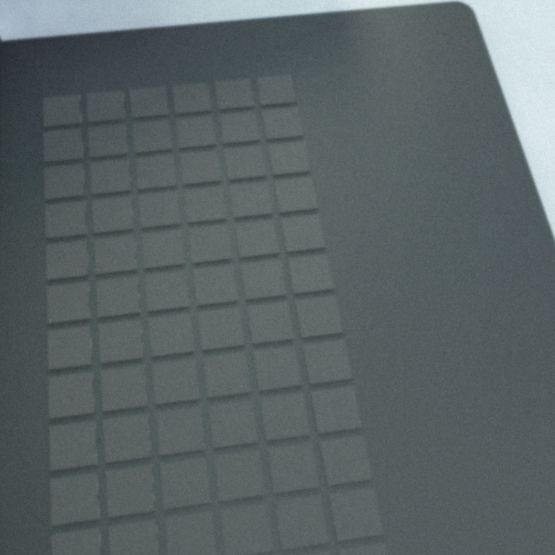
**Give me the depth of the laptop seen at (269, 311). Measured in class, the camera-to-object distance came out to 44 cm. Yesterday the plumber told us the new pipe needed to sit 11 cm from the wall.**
44 cm.

